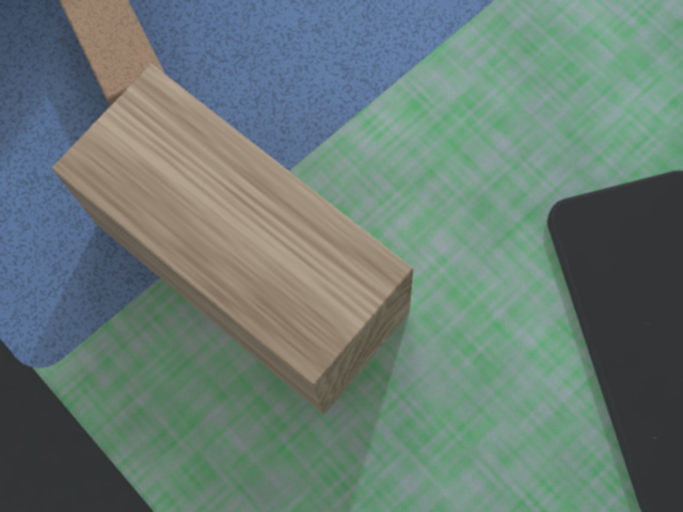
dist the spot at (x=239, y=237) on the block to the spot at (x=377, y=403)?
106 mm
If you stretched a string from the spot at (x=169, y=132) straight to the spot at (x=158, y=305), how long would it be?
93 mm
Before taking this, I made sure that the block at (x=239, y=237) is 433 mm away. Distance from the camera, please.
433 mm
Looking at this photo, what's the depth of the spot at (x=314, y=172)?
519 mm
